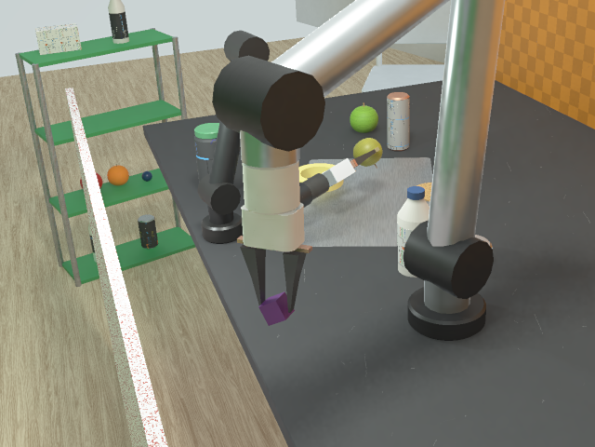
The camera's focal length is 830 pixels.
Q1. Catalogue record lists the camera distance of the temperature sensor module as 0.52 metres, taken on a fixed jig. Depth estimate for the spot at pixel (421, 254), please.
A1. Approximately 1.257 metres

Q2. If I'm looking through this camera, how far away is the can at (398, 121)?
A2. Approximately 1.965 metres

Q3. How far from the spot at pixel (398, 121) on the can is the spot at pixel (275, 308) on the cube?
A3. Approximately 0.997 metres

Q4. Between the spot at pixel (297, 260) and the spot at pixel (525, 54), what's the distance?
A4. Approximately 1.51 metres

